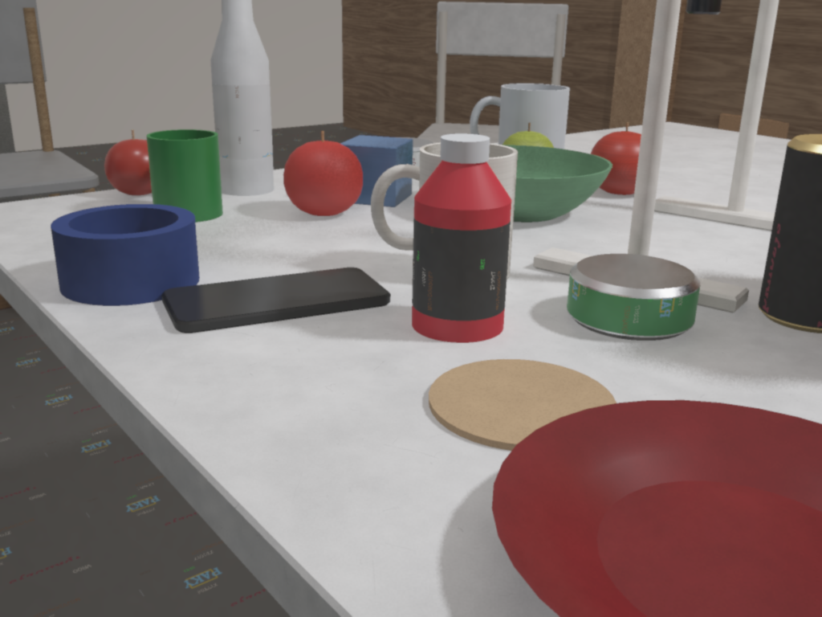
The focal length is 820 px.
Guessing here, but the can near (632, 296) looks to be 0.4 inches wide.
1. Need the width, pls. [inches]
3.2 inches.
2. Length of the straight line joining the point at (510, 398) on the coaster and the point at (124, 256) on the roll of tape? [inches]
11.3 inches.
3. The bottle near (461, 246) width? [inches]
2.3 inches.
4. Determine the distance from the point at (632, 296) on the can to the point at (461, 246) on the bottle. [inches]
4.5 inches.
